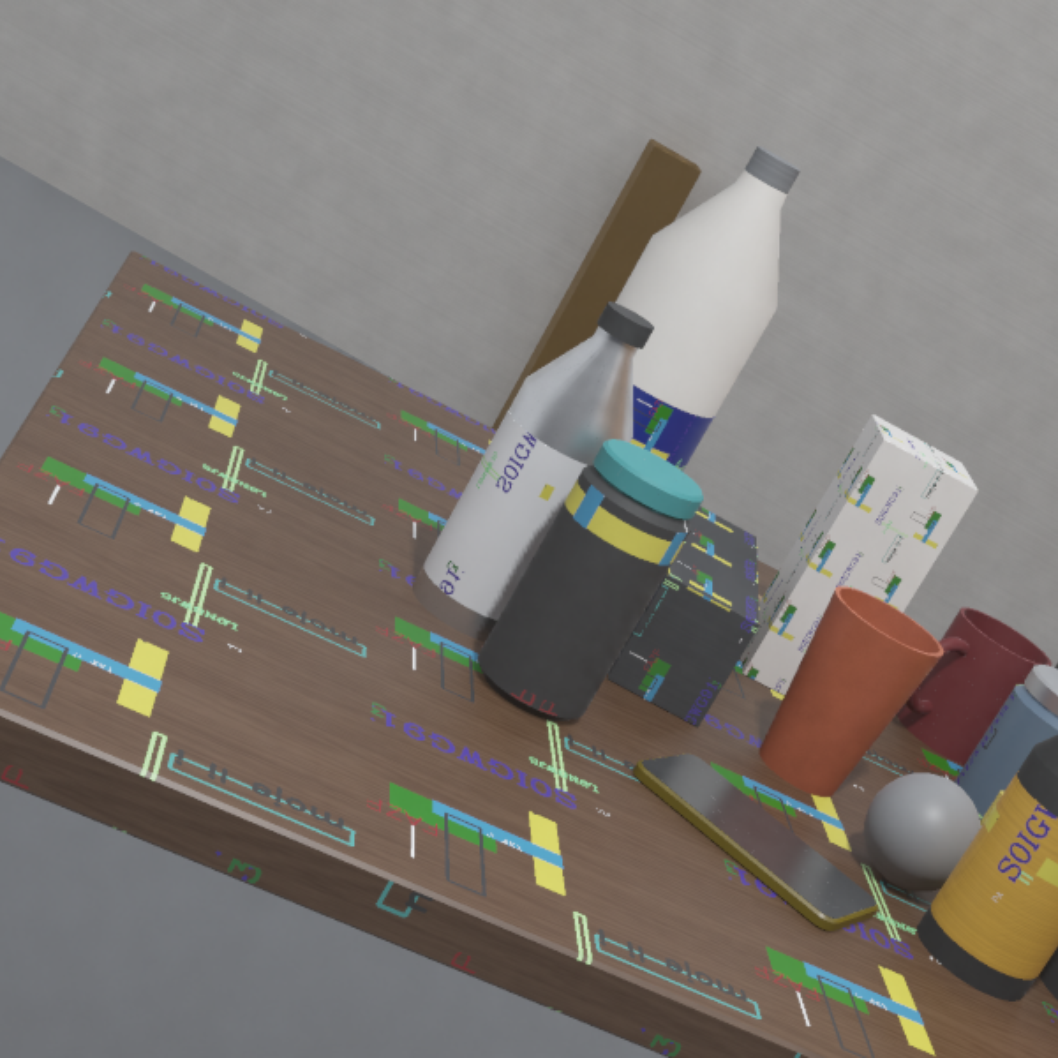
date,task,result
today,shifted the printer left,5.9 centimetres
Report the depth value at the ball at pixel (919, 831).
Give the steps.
Physical span ~ 5.8 cm
Edges: (872, 799), (960, 856)
Span in the image = sqrt((960 - 872)**2 + (856 - 799)**2) = 105 px
Focal length ~ 2040 px
Distance from the camera = focal length * physical span / span in the image = 2040 * 5.8 / 105 = 112.7 cm
